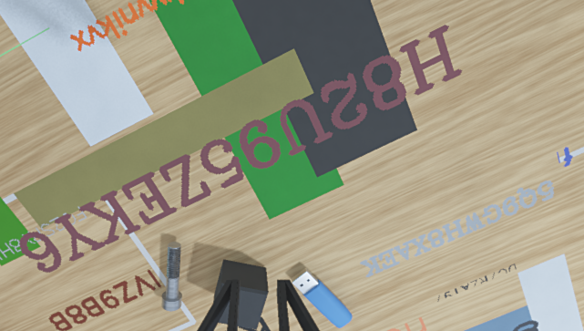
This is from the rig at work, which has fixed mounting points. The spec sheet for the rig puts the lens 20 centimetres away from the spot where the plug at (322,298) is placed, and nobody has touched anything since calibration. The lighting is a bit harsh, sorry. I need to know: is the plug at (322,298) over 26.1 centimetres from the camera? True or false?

false

